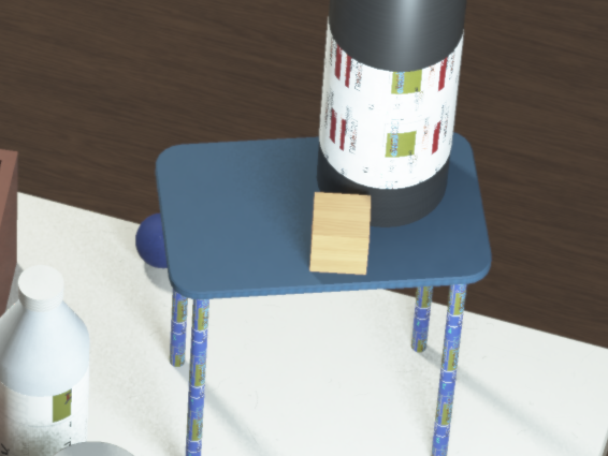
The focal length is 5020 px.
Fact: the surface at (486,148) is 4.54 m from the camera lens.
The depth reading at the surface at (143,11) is 4.63 m.
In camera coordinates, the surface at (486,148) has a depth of 4.54 m.
